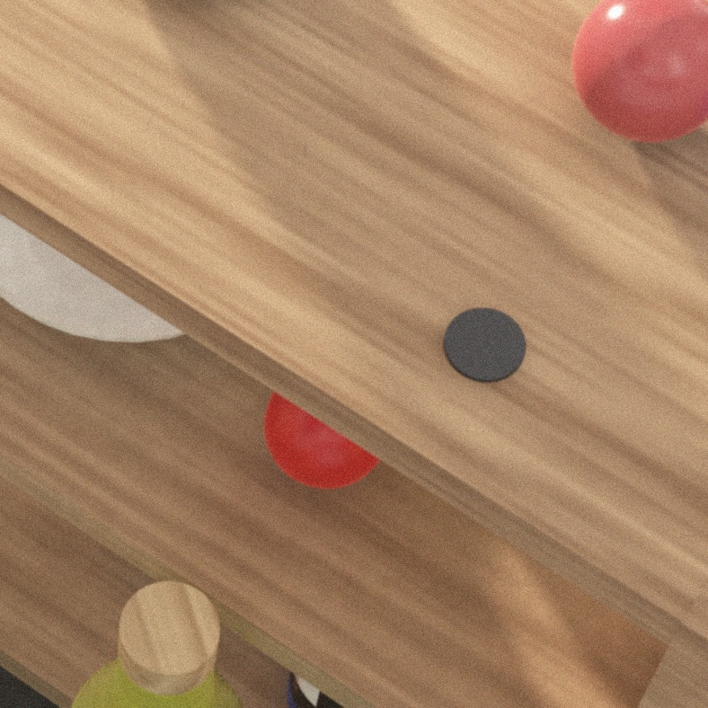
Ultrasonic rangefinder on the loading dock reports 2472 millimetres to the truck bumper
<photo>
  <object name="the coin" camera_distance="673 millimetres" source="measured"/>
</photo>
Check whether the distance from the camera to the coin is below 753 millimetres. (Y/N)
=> Y
